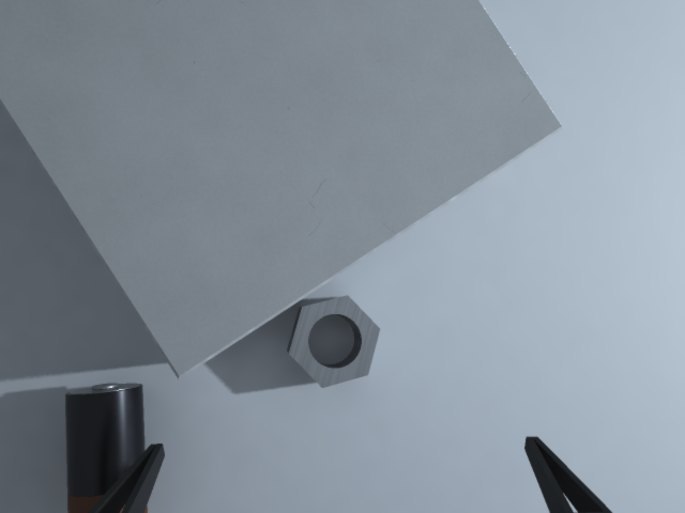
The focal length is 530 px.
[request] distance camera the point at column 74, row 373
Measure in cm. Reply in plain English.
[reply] The range from the camera to the point at column 74, row 373 is 20.5 centimetres.
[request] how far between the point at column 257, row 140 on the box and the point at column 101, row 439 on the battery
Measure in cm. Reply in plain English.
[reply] The 3D distance between the point at column 257, row 140 on the box and the point at column 101, row 439 on the battery comes to 11.5 centimetres.
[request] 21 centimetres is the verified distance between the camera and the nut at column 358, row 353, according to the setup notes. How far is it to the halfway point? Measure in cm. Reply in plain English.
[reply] That would be 10.5 centimetres.
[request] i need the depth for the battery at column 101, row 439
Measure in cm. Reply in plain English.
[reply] The z-distance from the camera to the battery at column 101, row 439 is 18.3 centimetres.
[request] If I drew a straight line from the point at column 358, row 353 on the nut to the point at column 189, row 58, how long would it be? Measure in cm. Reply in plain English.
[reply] The direct distance between the point at column 358, row 353 on the nut and the point at column 189, row 58 works out to 12.3 centimetres.
